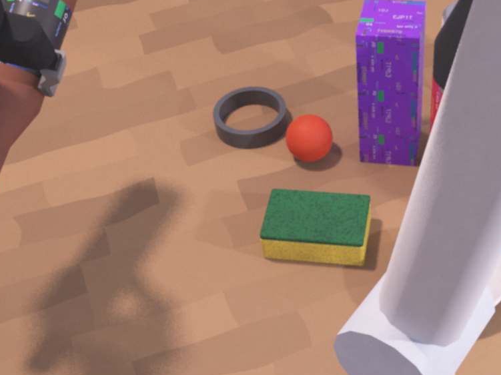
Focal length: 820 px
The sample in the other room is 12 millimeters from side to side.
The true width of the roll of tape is 89 millimeters.
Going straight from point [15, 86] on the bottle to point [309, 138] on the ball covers 348 millimeters.
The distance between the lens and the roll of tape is 987 millimeters.
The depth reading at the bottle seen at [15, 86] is 705 millimeters.
